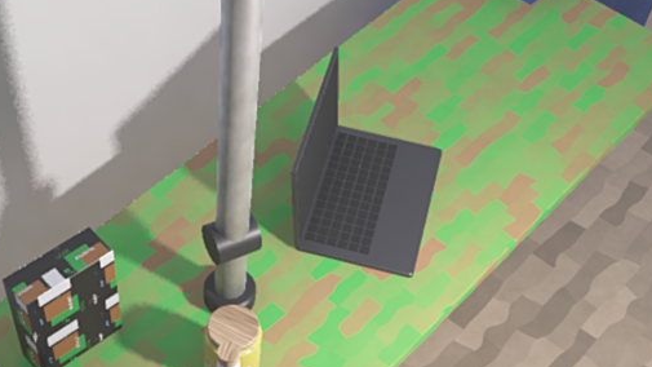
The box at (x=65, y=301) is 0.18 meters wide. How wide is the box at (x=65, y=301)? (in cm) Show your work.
True span = 18.0 cm (from the question)
No estimate is needed, so the answer is 18.0 cm.
